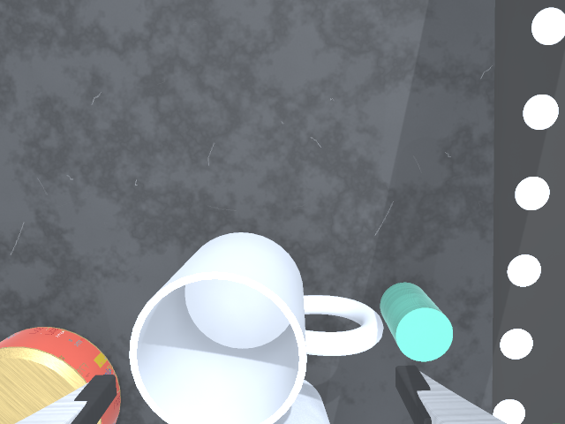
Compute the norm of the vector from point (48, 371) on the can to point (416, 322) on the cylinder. 19 centimeters.
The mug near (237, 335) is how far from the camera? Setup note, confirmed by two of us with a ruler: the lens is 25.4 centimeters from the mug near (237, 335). 25.4 centimeters.
